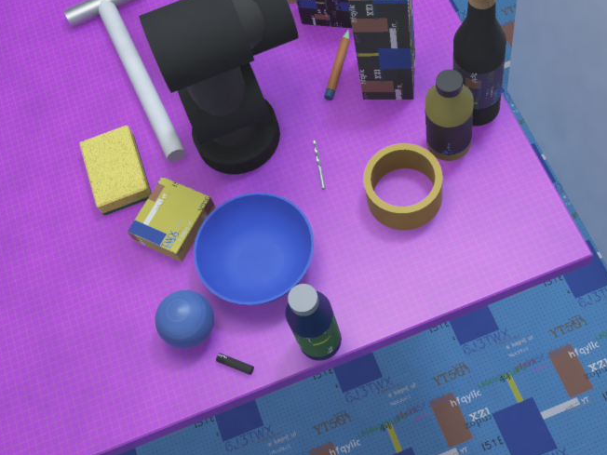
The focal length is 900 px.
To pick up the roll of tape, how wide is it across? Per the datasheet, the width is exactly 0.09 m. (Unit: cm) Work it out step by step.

True size = 9.0 cm, as given
Answer: 9.0 cm
